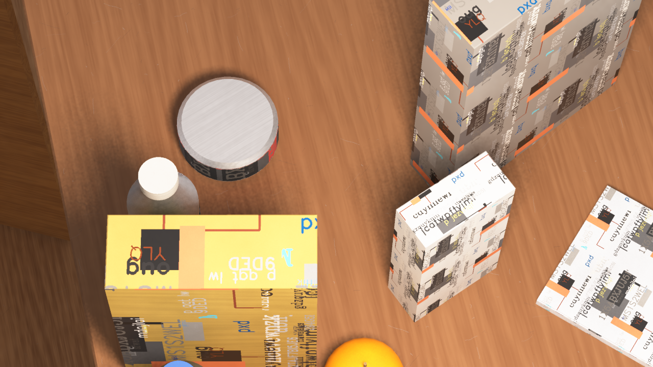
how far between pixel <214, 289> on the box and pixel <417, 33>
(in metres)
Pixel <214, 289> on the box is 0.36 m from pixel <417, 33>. The 3D distance between pixel <214, 289> on the box and pixel <417, 33> comes to 0.36 m.
